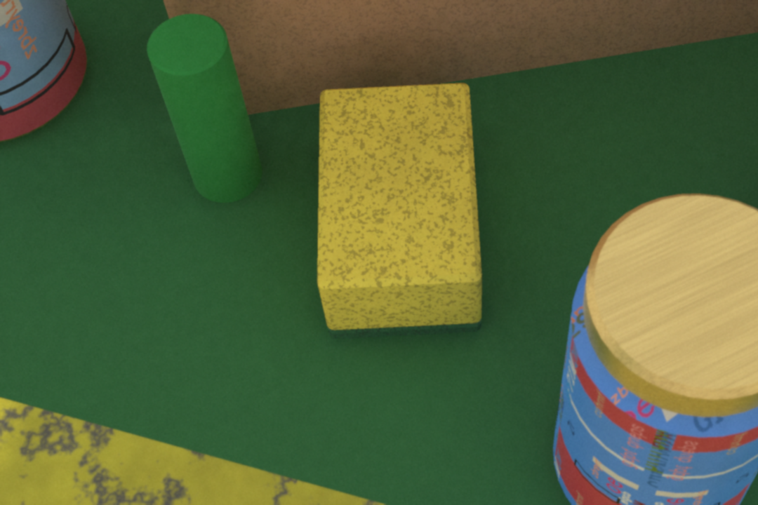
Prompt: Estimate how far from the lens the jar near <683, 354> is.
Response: 30.5 cm

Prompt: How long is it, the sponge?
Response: 9.3 cm

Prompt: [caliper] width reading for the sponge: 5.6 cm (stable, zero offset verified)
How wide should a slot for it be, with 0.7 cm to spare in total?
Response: 6.3 cm

